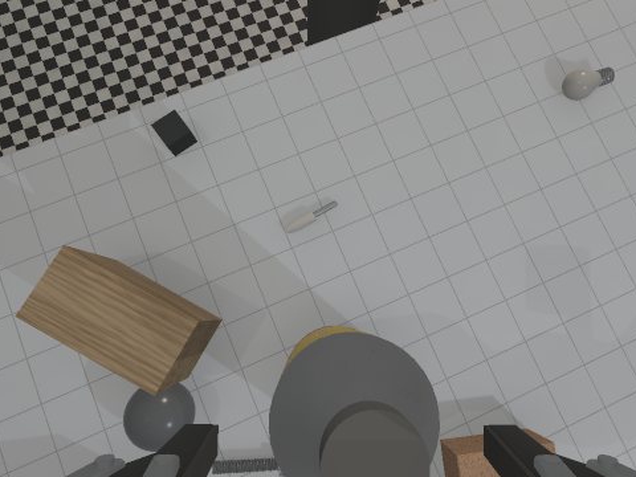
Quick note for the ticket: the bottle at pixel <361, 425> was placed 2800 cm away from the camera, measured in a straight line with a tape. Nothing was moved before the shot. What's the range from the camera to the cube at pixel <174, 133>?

29.7 cm

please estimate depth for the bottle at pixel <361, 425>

I think there's been a mix-up: it looks like 12.2 cm, not 2800 cm.

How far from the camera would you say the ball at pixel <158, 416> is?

24.8 cm

